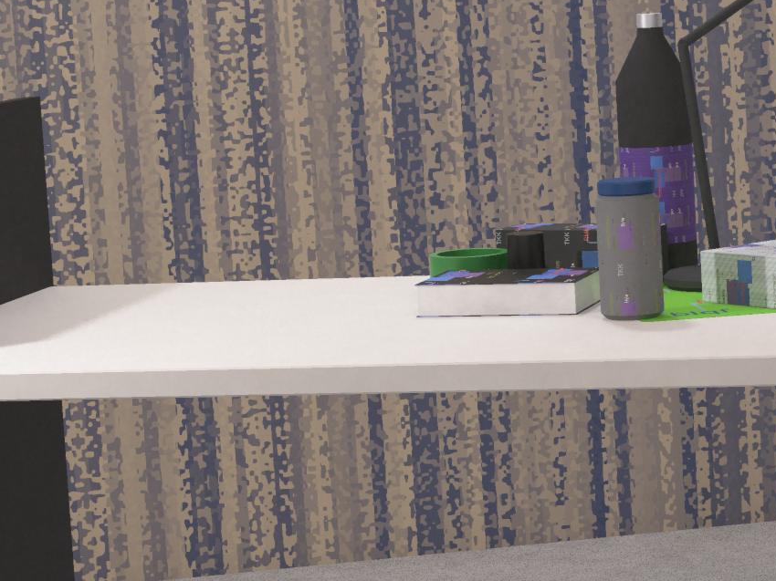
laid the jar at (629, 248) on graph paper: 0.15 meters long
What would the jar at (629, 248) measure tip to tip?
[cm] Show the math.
Physical span ≈ 15.0 cm, as given
No estimate is needed, so the answer is 15.0 cm.
